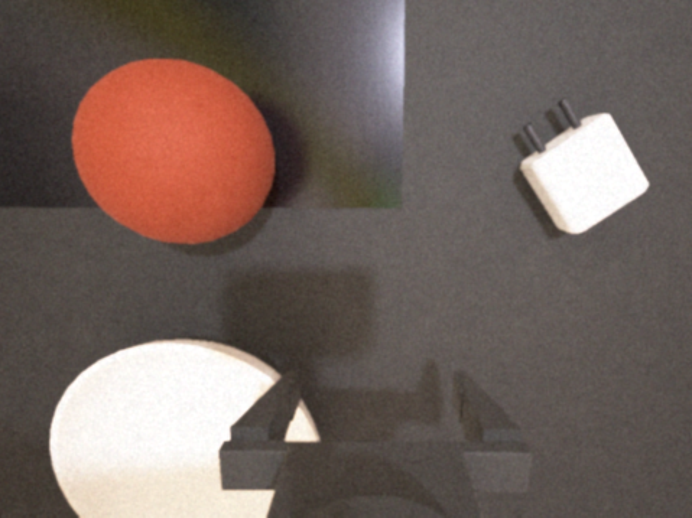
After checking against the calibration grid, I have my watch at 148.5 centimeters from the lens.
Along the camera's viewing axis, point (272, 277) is 22.3 centimeters out.
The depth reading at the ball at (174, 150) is 13.8 centimeters.
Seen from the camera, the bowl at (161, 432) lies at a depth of 25.2 centimeters.
